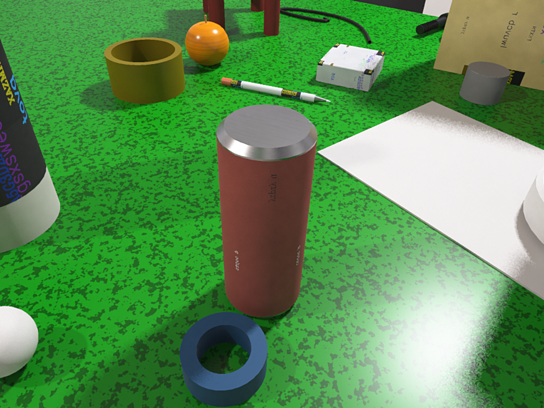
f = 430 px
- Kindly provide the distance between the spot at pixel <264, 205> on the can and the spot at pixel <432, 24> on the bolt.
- about 66 centimetres
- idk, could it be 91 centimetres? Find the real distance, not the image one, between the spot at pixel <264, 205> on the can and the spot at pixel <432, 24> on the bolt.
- about 66 centimetres
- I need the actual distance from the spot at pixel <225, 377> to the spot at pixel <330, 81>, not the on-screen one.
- about 44 centimetres
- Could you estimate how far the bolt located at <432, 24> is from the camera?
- about 74 centimetres
